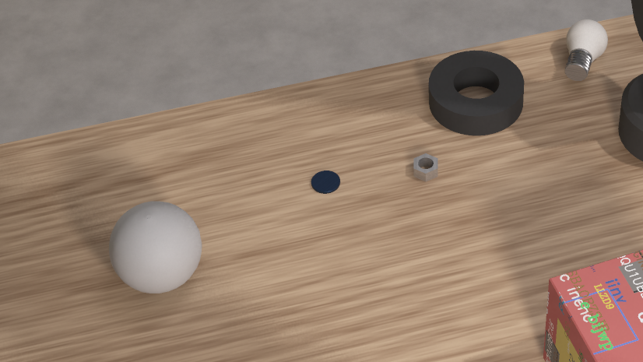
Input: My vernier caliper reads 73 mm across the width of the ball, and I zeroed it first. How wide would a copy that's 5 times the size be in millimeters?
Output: 365 mm
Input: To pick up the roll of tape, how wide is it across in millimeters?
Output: around 86 mm
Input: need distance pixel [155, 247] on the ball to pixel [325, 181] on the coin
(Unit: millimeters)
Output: around 189 mm
